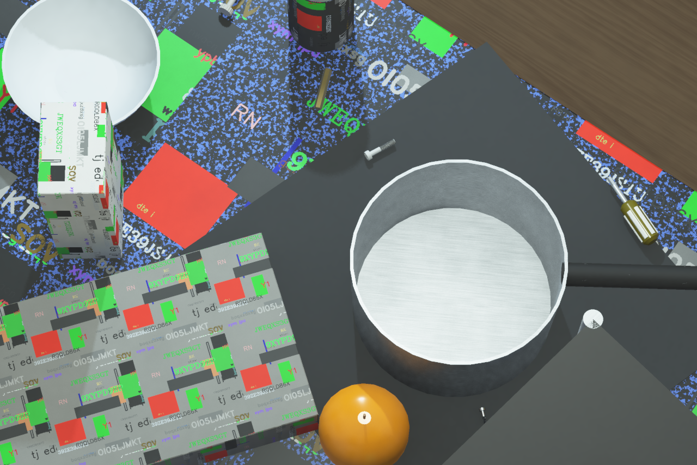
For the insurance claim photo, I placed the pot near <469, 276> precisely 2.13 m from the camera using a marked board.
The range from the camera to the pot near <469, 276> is 2.13 m.
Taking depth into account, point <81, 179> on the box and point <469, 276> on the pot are 0.4 m apart.
